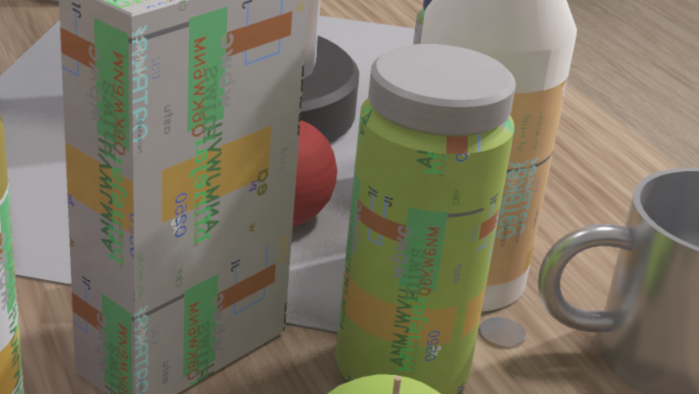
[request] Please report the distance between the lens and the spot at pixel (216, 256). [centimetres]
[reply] Roughly 47.2 cm
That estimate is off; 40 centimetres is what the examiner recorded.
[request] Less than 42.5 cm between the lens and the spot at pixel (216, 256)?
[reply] Yes
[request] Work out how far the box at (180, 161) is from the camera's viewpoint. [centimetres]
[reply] Roughly 36.6 cm
